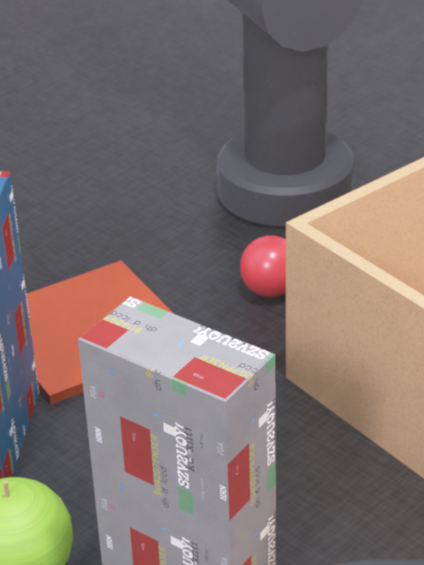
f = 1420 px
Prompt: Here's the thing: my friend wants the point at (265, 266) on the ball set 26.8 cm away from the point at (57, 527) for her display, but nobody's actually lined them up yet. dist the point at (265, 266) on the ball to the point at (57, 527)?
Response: 28.3 cm.

